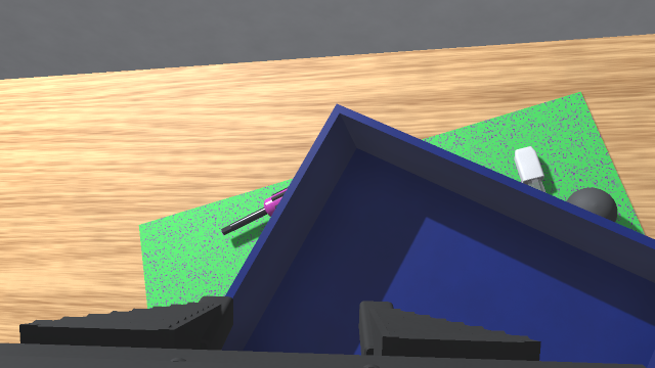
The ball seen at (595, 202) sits 43 cm from the camera.
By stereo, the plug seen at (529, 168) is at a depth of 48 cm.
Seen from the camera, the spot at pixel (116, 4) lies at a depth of 93 cm.
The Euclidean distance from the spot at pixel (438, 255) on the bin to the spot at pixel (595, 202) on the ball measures 13 cm.
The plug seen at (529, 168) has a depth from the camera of 48 cm.
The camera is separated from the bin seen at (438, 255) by 49 cm.
